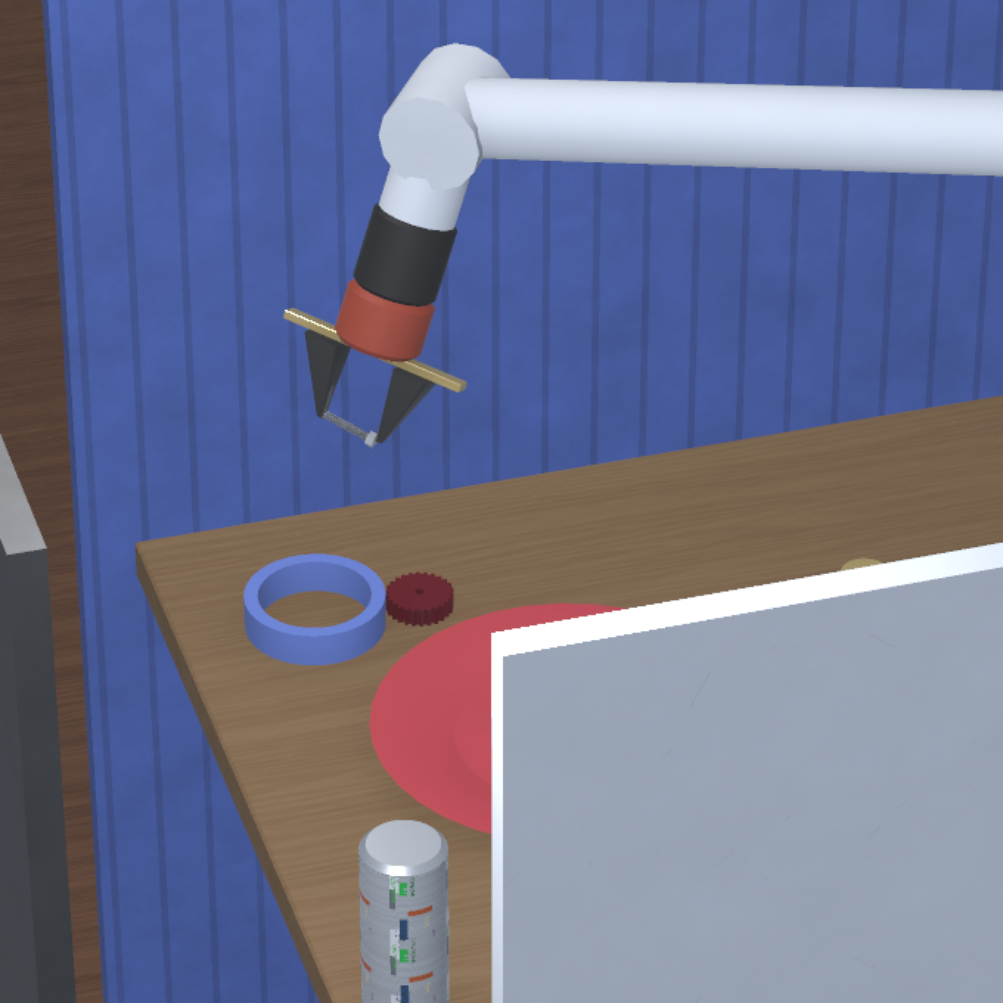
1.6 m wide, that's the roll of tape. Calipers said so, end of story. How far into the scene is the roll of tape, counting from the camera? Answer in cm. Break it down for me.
1.6 m can't be right, so I'll go by the picture.
Actual size ≈ 9.4 cm
Opposite edges: (244, 609), (385, 609)
Apparent size = 385 − 244 = 141 px
Focal length ≈ 5130 px
Distance from the camera = focal length × actual size ÷ apparent size = 5130 × 9.4 ÷ 141 = 342.0 cm
